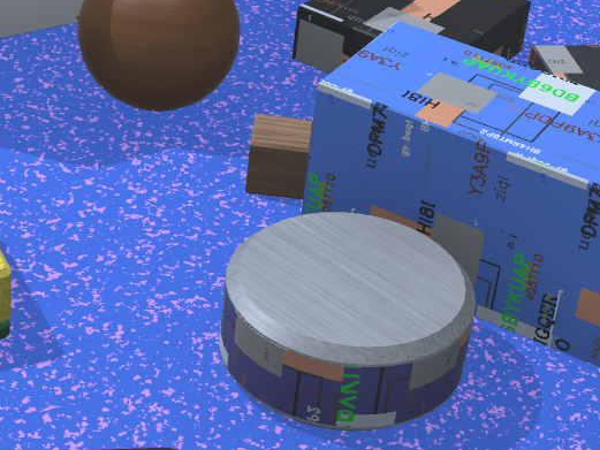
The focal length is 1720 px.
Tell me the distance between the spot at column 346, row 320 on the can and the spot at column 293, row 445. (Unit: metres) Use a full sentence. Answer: A string stretched from the spot at column 346, row 320 on the can to the spot at column 293, row 445 would measure 0.044 meters.
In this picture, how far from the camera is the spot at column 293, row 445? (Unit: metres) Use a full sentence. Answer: The camera is separated from the spot at column 293, row 445 by 0.562 meters.
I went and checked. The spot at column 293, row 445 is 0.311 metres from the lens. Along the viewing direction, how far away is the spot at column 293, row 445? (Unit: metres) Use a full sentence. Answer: Along the camera's viewing axis, the spot at column 293, row 445 is 0.311 meters out.
